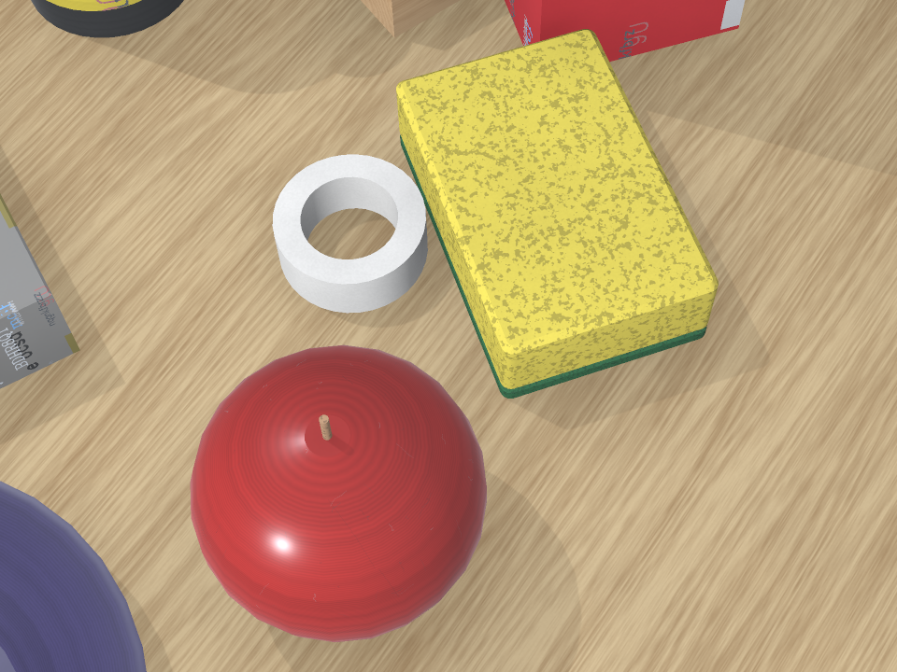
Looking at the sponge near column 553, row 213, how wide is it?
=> roughly 76 mm
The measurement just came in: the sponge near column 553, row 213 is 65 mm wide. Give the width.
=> 65 mm
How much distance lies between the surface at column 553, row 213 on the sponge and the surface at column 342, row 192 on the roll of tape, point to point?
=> roughly 66 mm
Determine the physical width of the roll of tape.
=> roughly 42 mm
